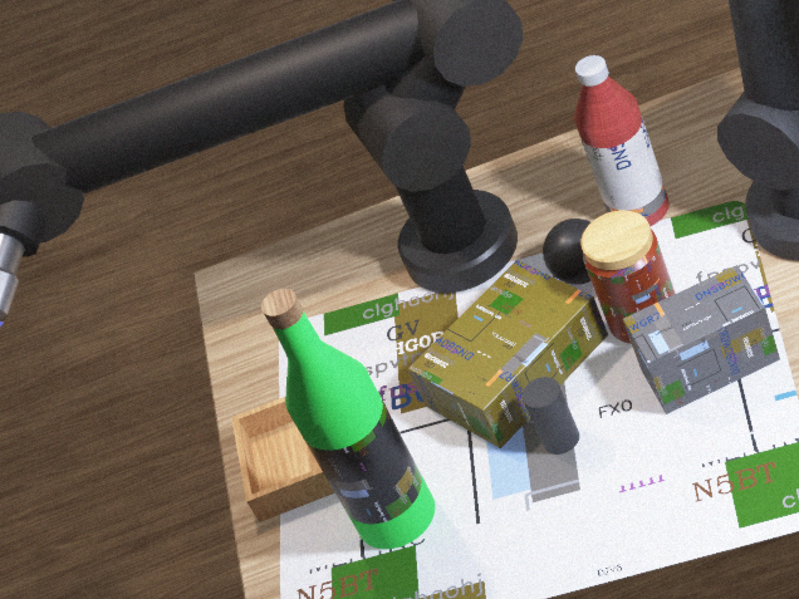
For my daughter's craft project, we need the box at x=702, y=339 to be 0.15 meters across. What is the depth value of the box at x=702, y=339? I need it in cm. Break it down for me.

True size ≈ 12.6 cm
Edge pixels: (640, 368), (764, 309)
Size in pixels = sqrt((764 - 640)^2 + (368 - 309)^2) = 137 px
Focal length ≈ 1950 px
Depth = focal length * true size / size in pixels = 1950 * 12.6 / 137 = 179.3 cm
